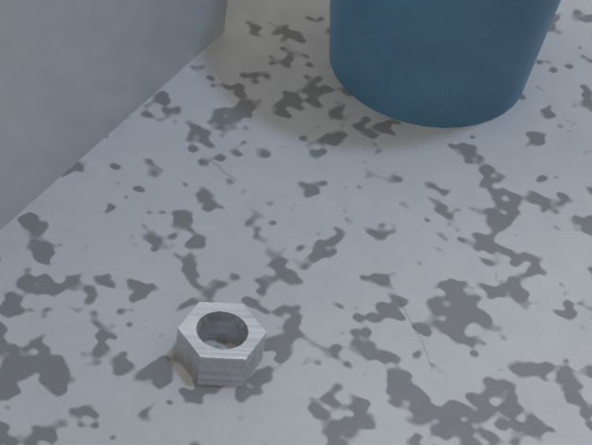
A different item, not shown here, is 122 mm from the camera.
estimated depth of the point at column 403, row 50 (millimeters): 479
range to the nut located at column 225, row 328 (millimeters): 432
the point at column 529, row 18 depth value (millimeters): 476
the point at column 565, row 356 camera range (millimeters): 444
